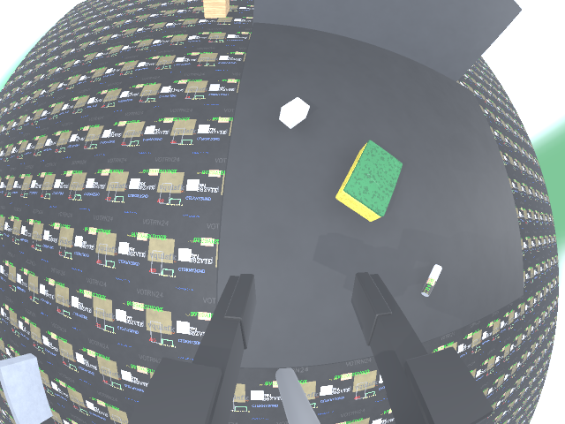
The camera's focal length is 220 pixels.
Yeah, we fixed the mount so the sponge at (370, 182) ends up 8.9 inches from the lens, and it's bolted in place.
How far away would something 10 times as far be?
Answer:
89 inches.
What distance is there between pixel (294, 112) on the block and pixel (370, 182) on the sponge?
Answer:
~4.7 inches.
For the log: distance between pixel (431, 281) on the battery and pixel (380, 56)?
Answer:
~16.9 inches.
